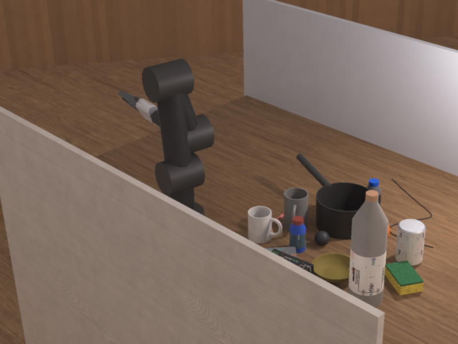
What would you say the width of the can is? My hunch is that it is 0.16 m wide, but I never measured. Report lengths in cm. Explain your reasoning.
Depth ≈ 228.1 cm
Opposite edges: (396, 240), (424, 243)
Apparent size = √((424 − 396)² + (243 − 240)²) = 28 px
Focal length ≈ 850 px
Physical size = depth × apparent size ÷ focal length = 228.1 × 28 ÷ 850 = 7.5 cm
